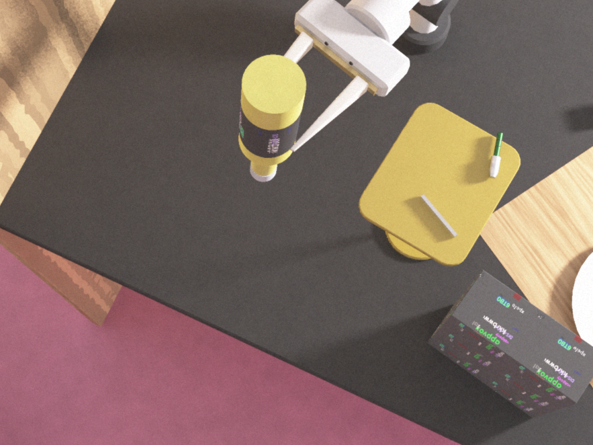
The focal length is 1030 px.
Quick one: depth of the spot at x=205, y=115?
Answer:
54.2 inches.
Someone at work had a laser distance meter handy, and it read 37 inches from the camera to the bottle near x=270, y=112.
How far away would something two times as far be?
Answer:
74 inches.
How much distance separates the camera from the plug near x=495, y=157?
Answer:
44.8 inches.
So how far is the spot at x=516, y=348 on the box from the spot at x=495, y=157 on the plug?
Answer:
8.3 inches.
